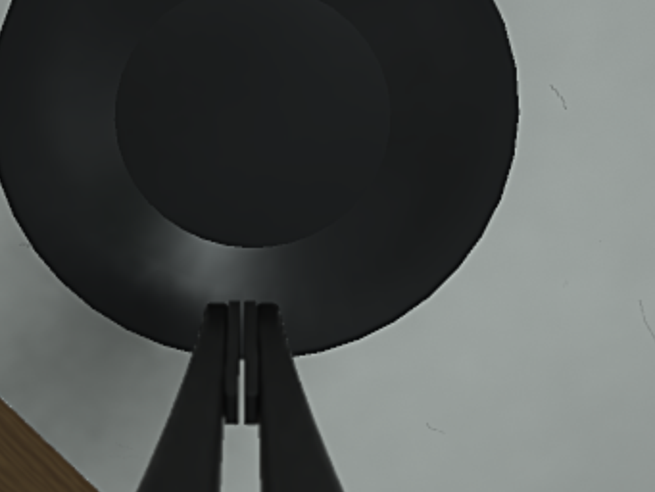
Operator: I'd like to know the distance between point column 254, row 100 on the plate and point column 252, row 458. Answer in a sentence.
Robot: The 3D distance between point column 254, row 100 on the plate and point column 252, row 458 comes to 158 mm.
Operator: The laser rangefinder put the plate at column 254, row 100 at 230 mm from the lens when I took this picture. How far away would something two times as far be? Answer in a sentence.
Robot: That would be 460 mm.
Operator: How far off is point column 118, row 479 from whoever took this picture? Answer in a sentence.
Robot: In camera coordinates, point column 118, row 479 has a depth of 307 mm.
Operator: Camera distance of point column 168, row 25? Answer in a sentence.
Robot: The range from the camera to point column 168, row 25 is 216 mm.
